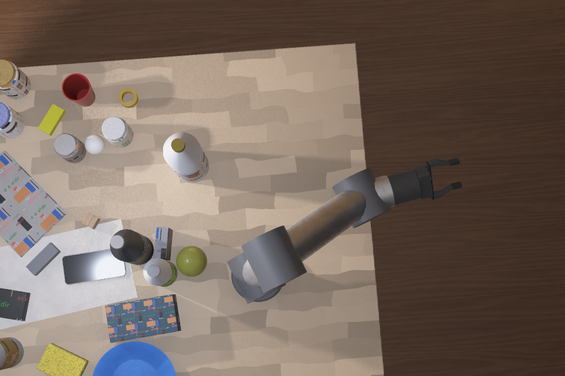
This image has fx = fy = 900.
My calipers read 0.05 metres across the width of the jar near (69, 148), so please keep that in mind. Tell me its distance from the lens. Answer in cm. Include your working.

Real span = 5.0 cm (as stated)
Endpoints: (62, 158), (76, 138)
Span in the image = √((76 − 62)² + (158 − 138)²) = 24 px
Depth = focal length × real span ÷ span in the image = 900 × 5.0 ÷ 24 = 187.5 cm
